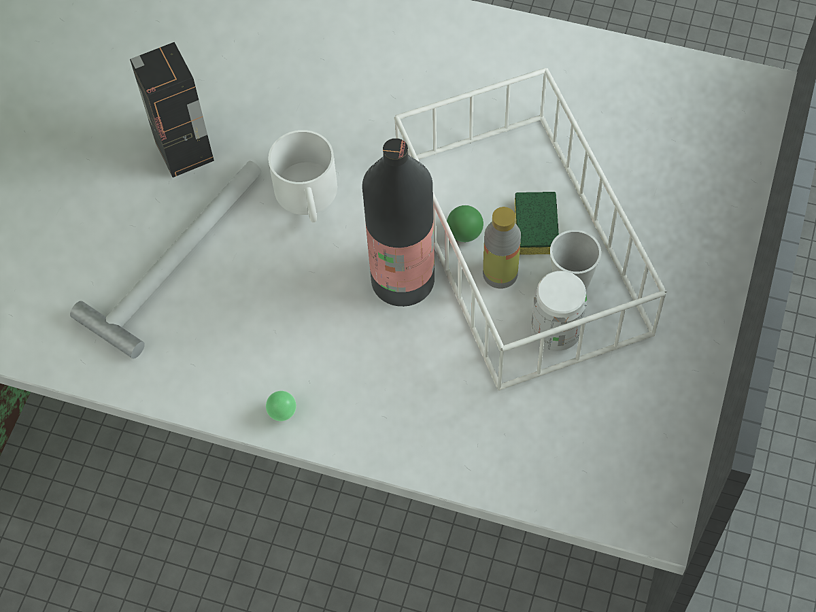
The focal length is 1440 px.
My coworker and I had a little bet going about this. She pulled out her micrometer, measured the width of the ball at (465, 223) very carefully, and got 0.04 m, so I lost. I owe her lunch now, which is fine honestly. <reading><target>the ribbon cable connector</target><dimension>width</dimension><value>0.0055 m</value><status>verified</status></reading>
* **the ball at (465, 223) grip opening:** 0.04 m.
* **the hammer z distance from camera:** 1.72 m.
